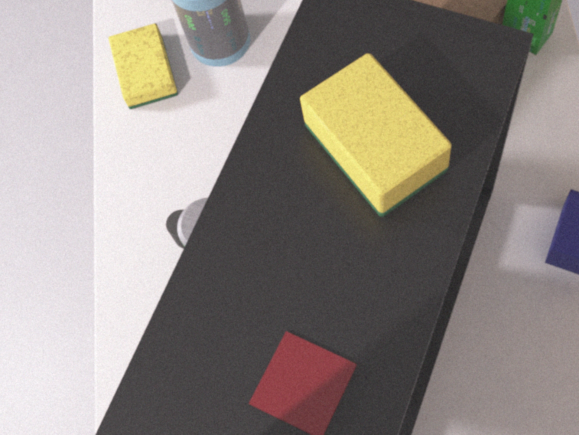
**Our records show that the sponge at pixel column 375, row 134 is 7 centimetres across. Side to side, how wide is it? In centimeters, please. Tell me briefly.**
7 centimetres

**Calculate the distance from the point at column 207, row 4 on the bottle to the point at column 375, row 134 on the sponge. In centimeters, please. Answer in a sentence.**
I get 41 centimetres.

